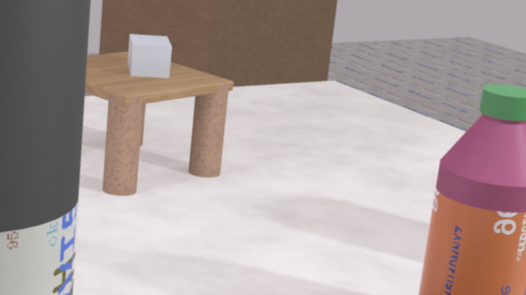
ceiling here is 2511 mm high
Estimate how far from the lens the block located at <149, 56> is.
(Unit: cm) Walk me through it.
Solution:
True size ≈ 3.3 cm
Opposite edges: (128, 54), (170, 57)
Size in pixels = √((170 − 128)² + (57 − 54)²) = 42 px
Focal length ≈ 1250 px
Distance = focal length × true size ÷ size in pixels = 1250 × 3.3 ÷ 42 = 98.2 cm
